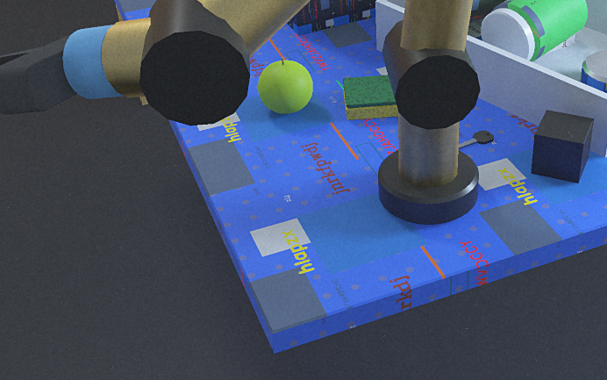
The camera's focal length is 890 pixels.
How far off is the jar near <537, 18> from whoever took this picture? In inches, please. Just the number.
43
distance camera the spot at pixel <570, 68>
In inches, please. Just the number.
46
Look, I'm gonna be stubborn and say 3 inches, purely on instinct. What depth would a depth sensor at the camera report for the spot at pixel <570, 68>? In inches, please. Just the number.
46
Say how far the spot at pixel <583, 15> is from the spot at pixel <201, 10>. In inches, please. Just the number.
25
